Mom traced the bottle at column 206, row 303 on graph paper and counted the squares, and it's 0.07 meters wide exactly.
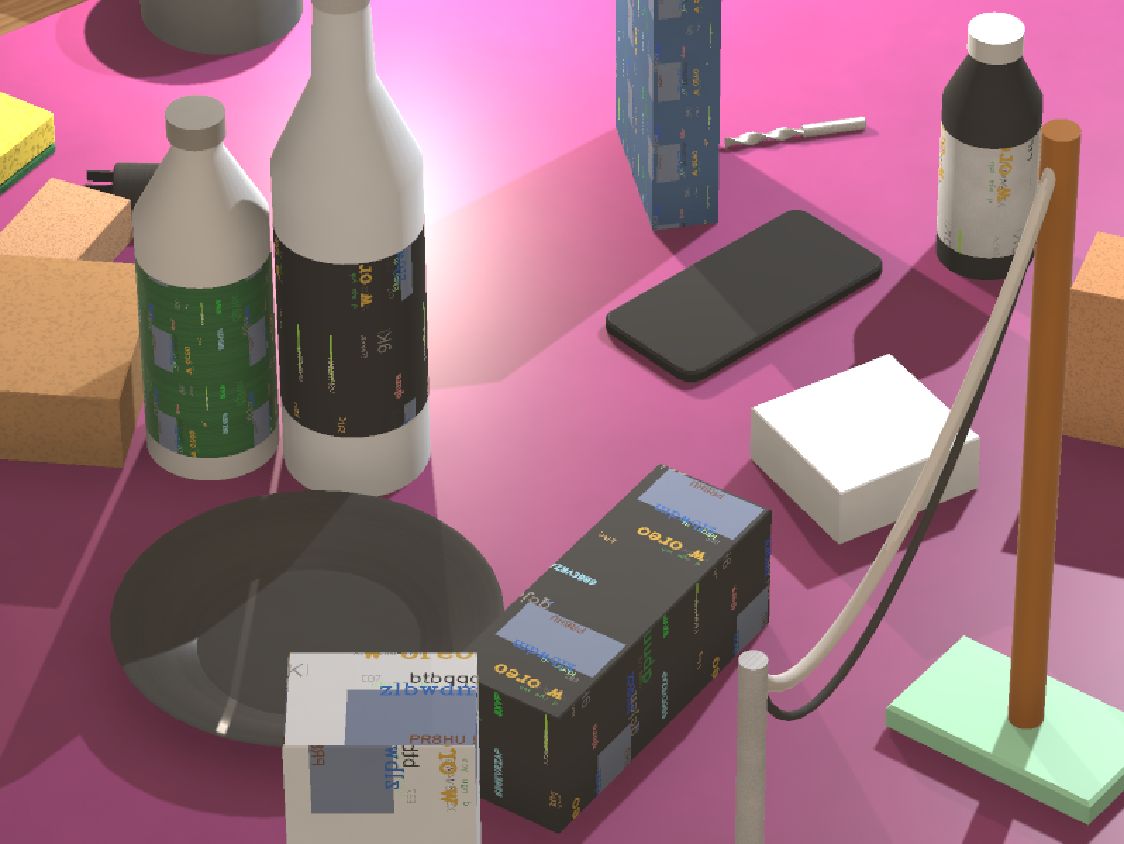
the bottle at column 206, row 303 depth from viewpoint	2.84 meters.
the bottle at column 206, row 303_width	0.07 meters.
